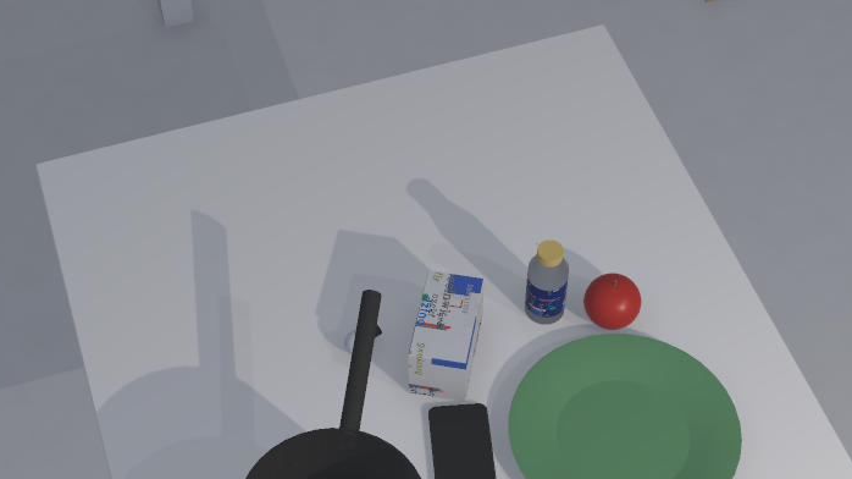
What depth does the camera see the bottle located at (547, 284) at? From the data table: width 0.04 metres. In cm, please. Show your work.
True size ≈ 4.0 cm (as stated)
Opposite edges: (528, 280), (567, 284)
Size in the image = √((567 - 528)² + (284 - 280)²) = 39 px
Focal length ≈ 1570 px
Distance from the camera = focal length × true size / size in the image = 1570 × 4.0 / 39 = 161.0 cm
